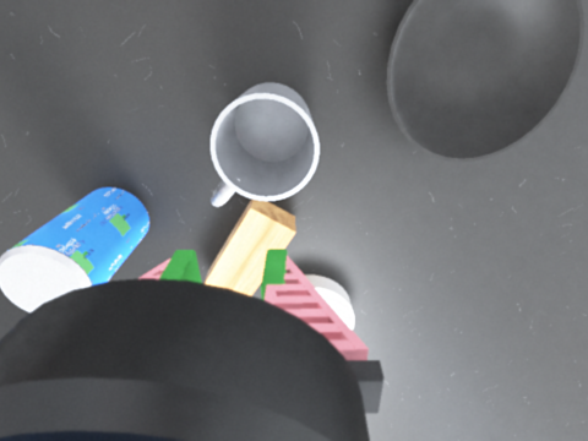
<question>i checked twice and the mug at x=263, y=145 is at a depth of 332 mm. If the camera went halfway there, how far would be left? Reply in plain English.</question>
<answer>That comes to 166 mm.</answer>
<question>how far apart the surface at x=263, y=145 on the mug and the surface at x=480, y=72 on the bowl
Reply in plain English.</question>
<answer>I get 217 mm.</answer>
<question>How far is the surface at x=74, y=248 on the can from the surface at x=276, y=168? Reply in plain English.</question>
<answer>180 mm</answer>
